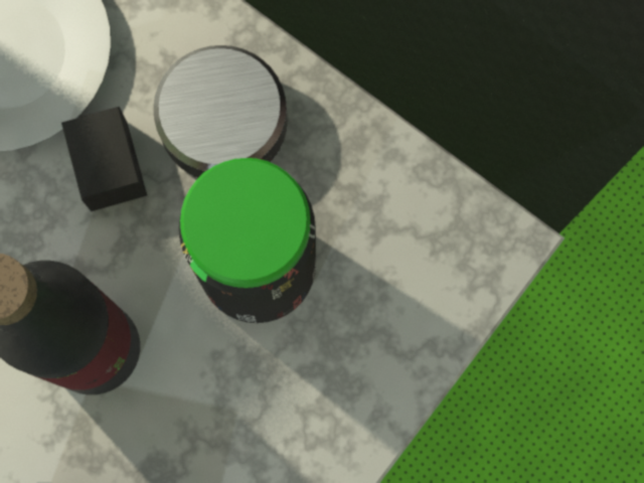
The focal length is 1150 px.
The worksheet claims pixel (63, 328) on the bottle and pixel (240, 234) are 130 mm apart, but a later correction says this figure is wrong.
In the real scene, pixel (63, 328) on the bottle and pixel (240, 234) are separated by 105 mm, point to point.
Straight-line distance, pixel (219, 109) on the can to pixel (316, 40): 474 mm.
